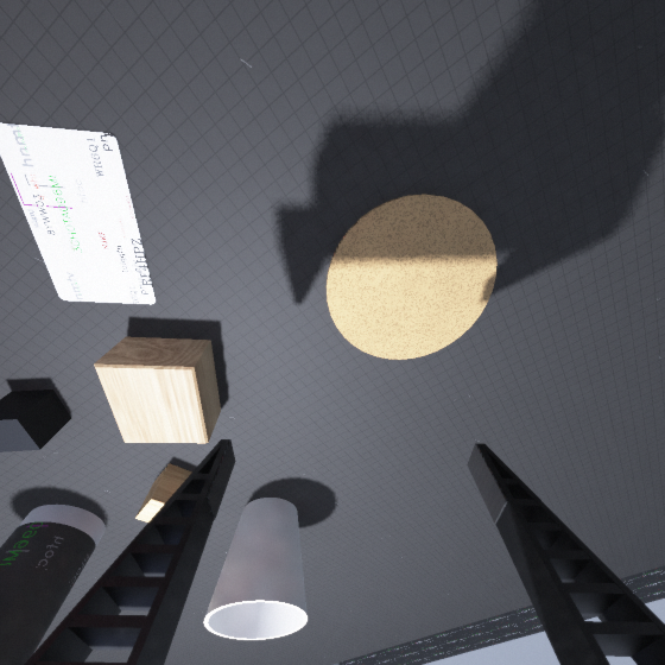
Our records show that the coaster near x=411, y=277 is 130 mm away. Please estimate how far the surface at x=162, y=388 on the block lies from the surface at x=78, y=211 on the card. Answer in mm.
78 mm
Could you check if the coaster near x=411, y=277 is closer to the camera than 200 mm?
yes
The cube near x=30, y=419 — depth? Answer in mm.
139 mm
